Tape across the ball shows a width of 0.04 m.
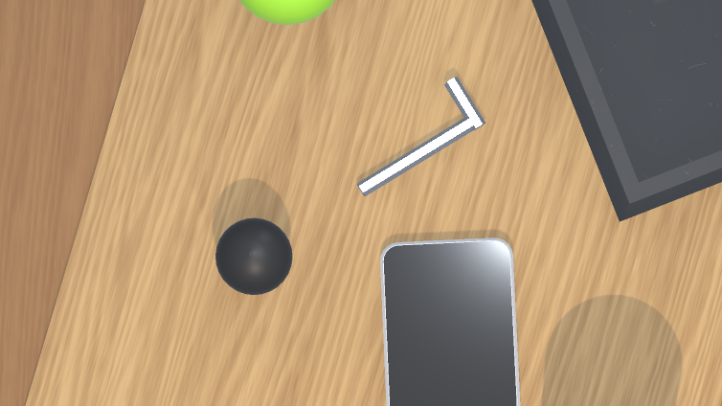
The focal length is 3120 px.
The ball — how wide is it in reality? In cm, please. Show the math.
Real span = 4.0 cm (your figure)
No estimate is needed, so the answer is 4.0 cm.
